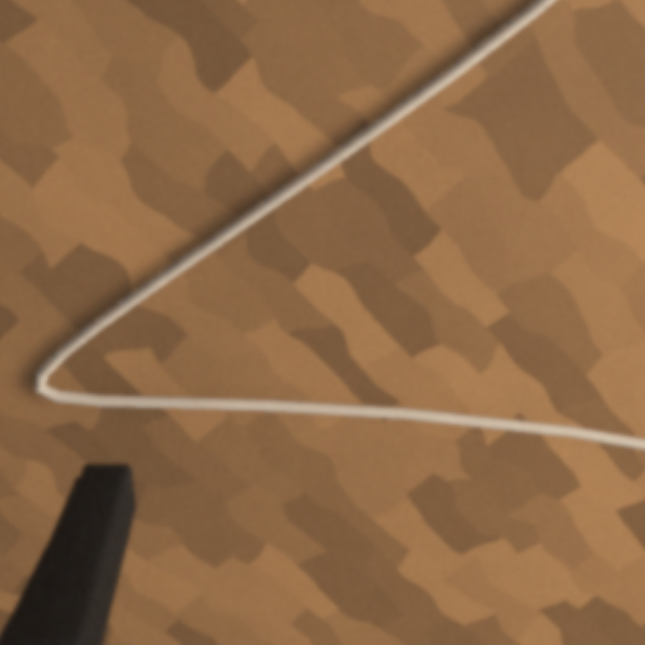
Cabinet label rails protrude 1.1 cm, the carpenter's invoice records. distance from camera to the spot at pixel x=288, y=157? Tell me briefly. The spot at pixel x=288, y=157 sits 19.5 cm from the camera.
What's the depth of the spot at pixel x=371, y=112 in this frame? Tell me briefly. In camera coordinates, the spot at pixel x=371, y=112 has a depth of 19.1 cm.
